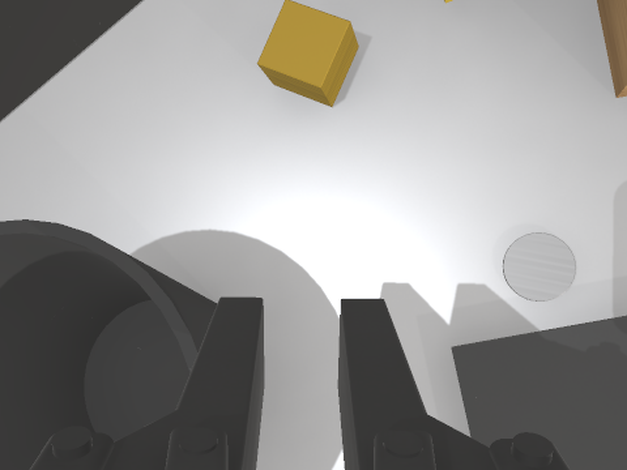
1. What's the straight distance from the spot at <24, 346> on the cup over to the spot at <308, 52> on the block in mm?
122 mm
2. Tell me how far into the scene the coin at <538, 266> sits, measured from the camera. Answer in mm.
209 mm
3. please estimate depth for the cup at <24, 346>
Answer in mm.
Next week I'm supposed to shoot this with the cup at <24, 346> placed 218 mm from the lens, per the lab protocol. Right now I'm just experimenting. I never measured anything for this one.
201 mm
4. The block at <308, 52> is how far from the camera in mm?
208 mm
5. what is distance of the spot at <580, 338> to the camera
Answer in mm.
200 mm
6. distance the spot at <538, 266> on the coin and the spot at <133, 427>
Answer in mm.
139 mm
